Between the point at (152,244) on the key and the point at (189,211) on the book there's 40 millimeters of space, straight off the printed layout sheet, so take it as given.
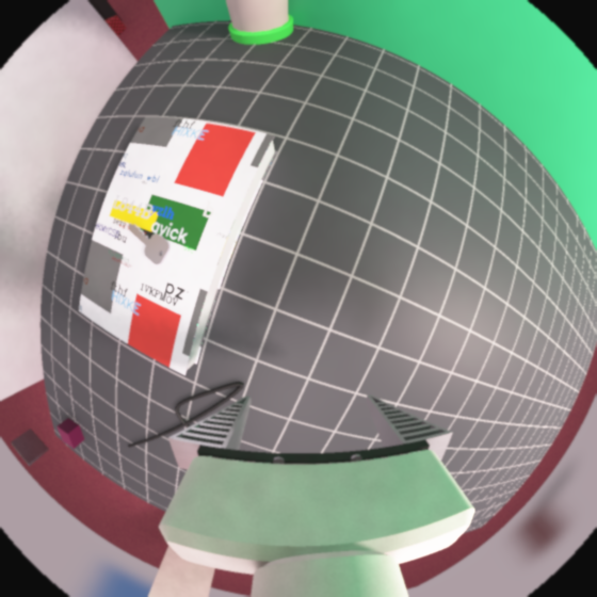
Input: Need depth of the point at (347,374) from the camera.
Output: approx. 205 millimeters
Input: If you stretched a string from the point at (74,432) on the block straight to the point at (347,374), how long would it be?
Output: approx. 418 millimeters
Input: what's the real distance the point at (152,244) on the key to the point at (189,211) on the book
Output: 40 millimeters
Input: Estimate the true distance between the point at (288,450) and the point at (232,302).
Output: approx. 168 millimeters
